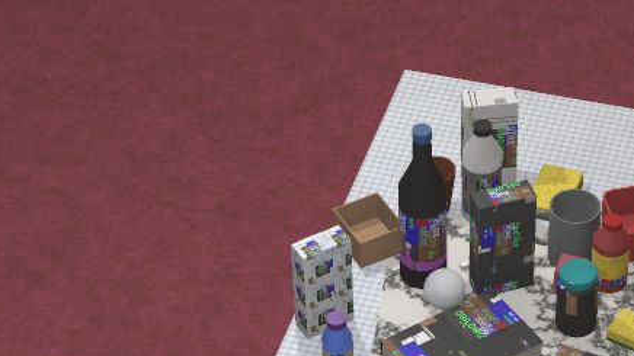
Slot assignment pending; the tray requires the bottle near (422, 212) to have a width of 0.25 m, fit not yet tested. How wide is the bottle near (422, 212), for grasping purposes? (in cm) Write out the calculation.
Depth ≈ 366.1 cm
Edges: (399, 206), (445, 206)
Span in the image = 445 - 399 = 46 px
Focal length ≈ 2350 px
Actual span = depth * span in the image / focal length = 366.1 * 46 / 2350 = 7.2 cm
